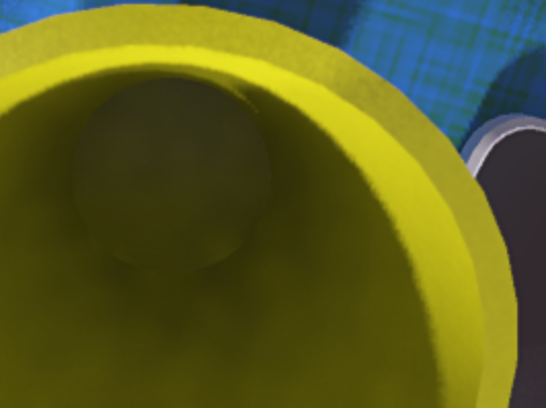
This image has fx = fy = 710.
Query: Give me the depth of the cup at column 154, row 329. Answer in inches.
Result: about 5 inches
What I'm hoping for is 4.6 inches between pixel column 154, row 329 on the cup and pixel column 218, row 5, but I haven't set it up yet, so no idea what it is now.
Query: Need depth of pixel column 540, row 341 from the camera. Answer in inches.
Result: about 6.2 inches
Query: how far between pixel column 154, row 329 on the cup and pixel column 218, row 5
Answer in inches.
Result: about 2.5 inches
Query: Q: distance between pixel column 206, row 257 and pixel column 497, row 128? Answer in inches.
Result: about 2.4 inches
